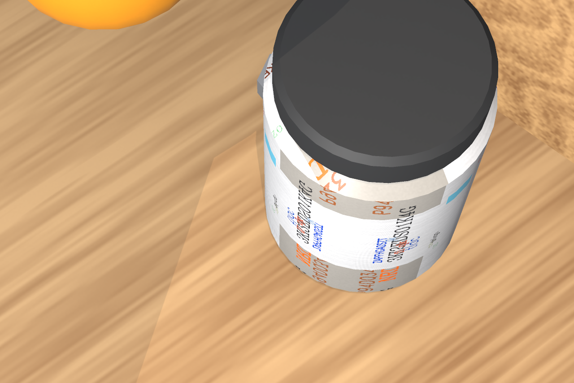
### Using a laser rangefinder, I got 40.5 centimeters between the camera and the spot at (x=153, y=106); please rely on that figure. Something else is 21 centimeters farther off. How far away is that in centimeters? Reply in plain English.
Going by the figure you gave, it's 61.5 centimeters.

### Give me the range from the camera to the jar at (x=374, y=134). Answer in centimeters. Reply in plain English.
The camera is 29.8 centimeters from the jar at (x=374, y=134).

